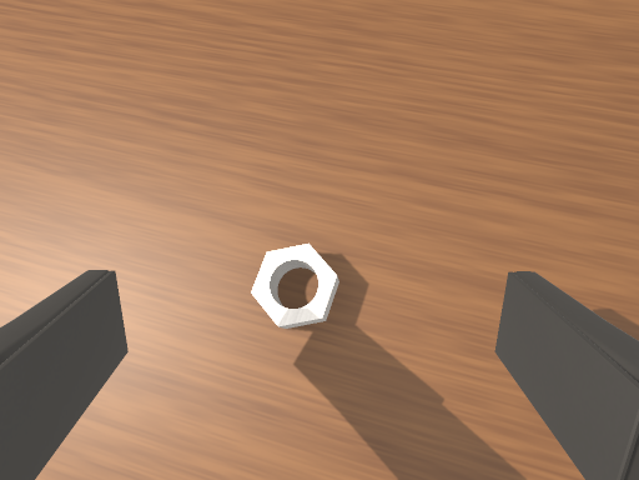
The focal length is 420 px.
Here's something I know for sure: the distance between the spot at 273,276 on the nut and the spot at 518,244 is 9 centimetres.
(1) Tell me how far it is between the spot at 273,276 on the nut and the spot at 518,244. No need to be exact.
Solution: 9 centimetres
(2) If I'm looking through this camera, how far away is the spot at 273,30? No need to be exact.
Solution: about 19 centimetres
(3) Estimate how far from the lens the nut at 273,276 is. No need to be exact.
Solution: about 15 centimetres
